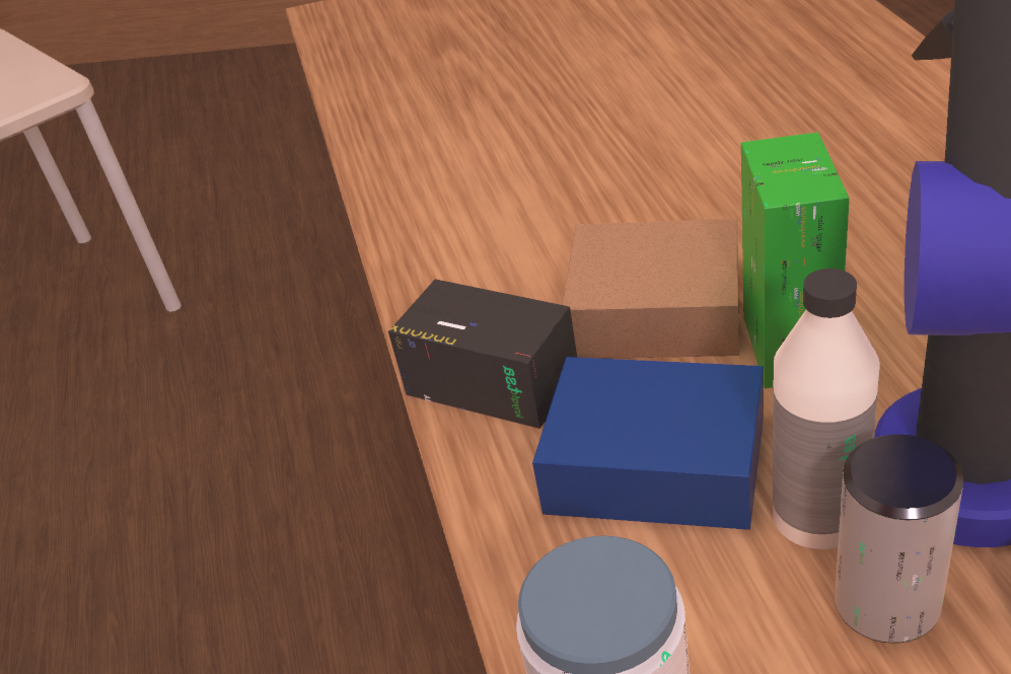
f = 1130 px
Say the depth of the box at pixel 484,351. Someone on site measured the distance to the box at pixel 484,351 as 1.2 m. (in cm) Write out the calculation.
Distance from the camera ≈ 120.0 cm (given)
No estimate is needed, so the answer is 120.0 cm.
